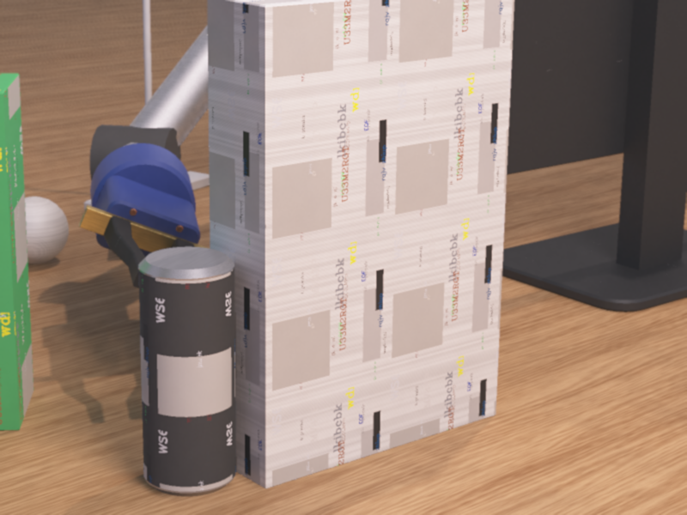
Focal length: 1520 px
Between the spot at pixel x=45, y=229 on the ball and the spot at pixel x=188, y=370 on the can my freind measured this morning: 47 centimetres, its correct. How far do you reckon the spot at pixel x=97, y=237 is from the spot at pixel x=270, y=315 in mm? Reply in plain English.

From the spot at pixel x=97, y=237 to the spot at pixel x=270, y=315 it is 238 millimetres.

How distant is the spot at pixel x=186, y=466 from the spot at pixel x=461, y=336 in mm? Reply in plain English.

A string stretched from the spot at pixel x=461, y=336 to the spot at pixel x=186, y=466 would measure 198 millimetres.

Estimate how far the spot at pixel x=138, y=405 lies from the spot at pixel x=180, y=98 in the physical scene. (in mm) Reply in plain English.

The Euclidean distance from the spot at pixel x=180, y=98 to the spot at pixel x=138, y=405 measures 313 millimetres.

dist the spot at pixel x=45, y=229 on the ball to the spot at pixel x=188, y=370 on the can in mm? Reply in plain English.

The spot at pixel x=45, y=229 on the ball and the spot at pixel x=188, y=370 on the can are 470 millimetres apart.

